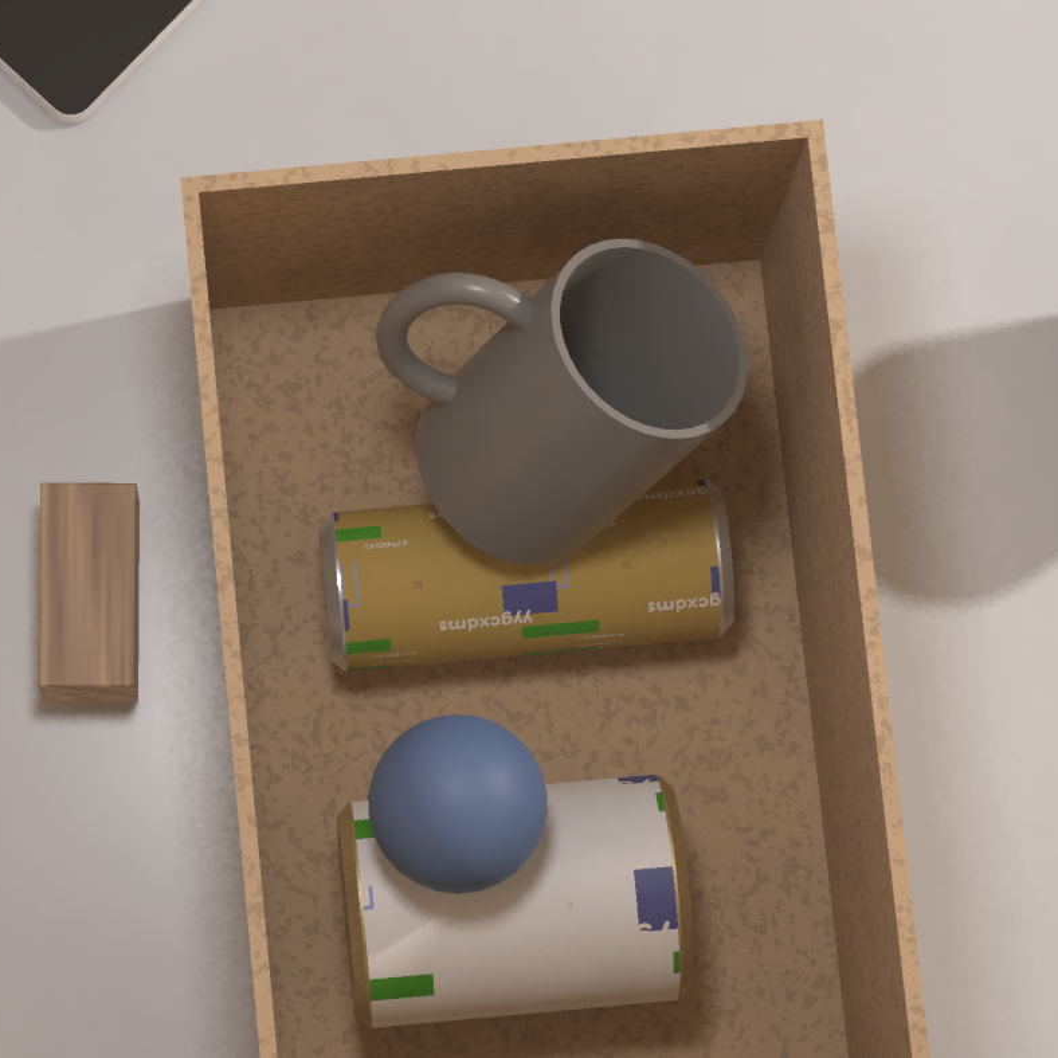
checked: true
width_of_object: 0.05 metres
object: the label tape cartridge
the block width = 0.03 metres
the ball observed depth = 1.58 metres
